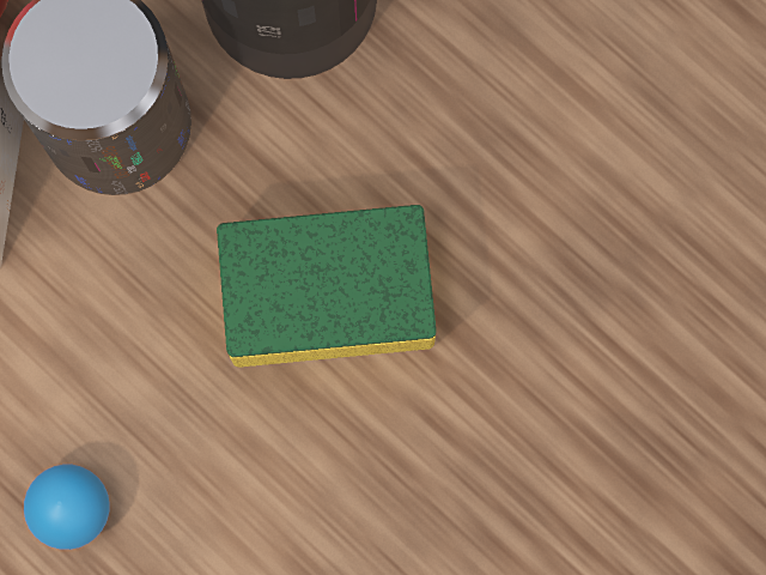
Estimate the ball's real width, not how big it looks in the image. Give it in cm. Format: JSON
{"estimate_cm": 3.8}
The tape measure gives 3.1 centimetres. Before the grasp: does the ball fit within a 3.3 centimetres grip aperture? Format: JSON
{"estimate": true}
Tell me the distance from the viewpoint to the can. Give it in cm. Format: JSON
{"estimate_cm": 67.3}
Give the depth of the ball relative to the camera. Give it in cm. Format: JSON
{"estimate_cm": 70.2}
